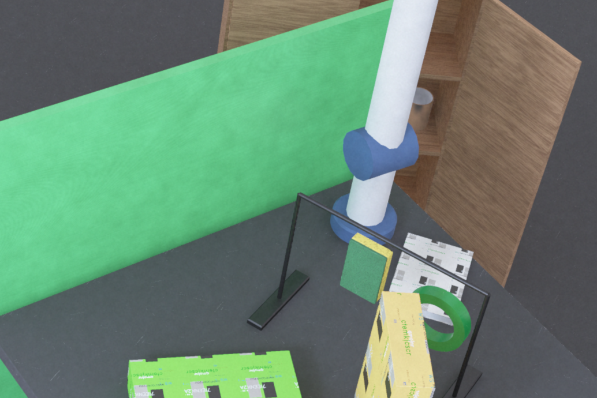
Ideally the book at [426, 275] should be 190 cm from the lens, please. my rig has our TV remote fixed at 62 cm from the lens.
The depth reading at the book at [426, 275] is 264 cm.
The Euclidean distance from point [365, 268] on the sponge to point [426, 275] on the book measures 31 cm.
